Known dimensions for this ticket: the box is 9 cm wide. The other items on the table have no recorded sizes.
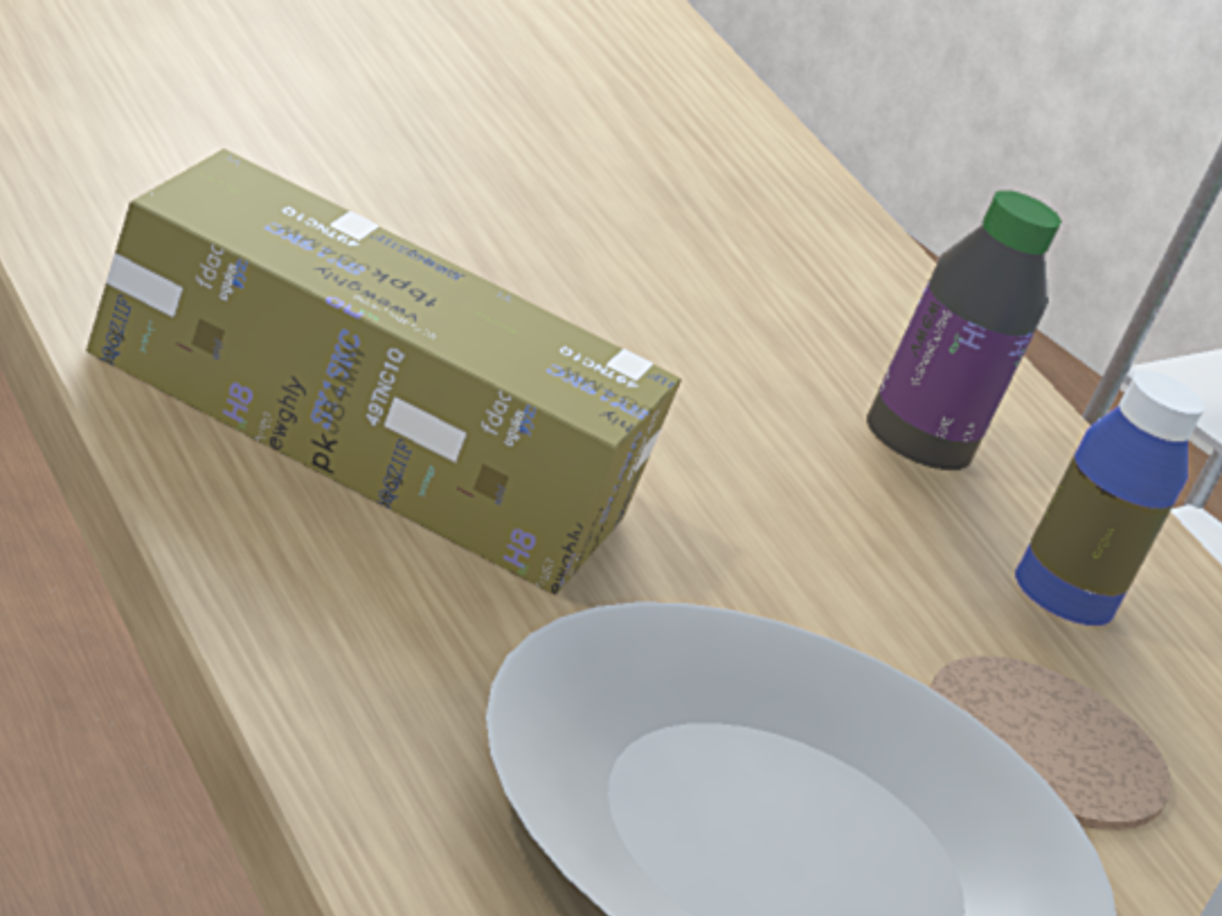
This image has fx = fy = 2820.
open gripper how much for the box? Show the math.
Actual size ≈ 9.0 cm, as given
There's nothing to calculate: the width is 9.0 cm.
